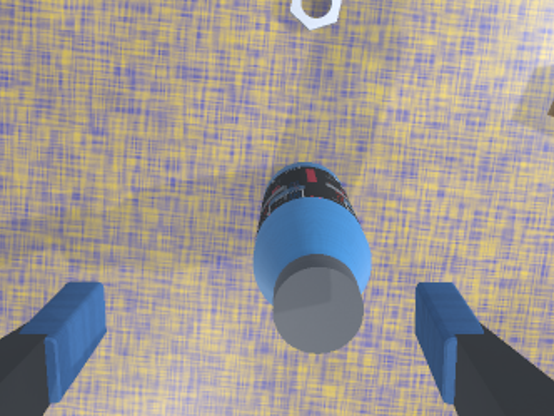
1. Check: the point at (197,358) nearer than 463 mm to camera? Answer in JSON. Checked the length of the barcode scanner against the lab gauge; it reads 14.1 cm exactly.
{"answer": true}
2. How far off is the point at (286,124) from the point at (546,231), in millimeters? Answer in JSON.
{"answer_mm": 166}
